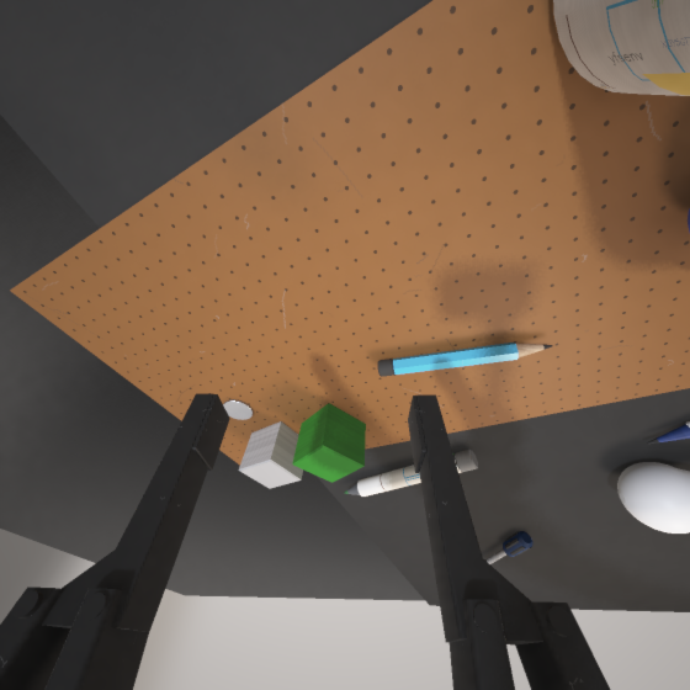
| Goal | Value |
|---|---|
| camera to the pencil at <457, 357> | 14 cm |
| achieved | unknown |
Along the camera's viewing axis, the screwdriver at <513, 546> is 35 cm out.
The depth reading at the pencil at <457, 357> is 18 cm.
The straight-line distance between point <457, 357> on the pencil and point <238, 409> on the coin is 17 cm.
